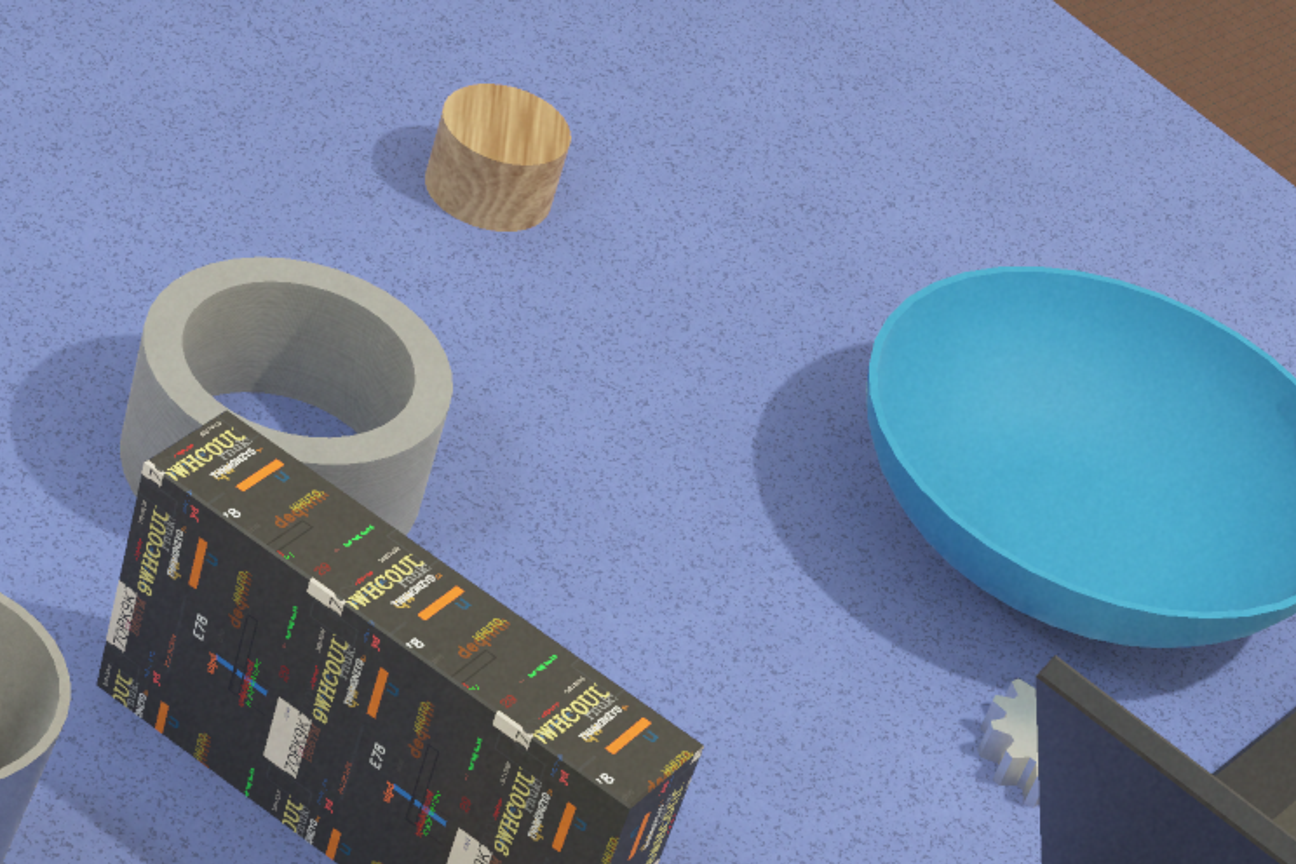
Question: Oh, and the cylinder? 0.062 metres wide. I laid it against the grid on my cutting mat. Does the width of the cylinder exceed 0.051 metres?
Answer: yes

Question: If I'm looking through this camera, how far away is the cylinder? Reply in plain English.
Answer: In camera coordinates, the cylinder has a depth of 1.683 metres.

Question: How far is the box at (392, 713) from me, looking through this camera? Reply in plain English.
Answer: In camera coordinates, the box at (392, 713) has a depth of 1.337 metres.

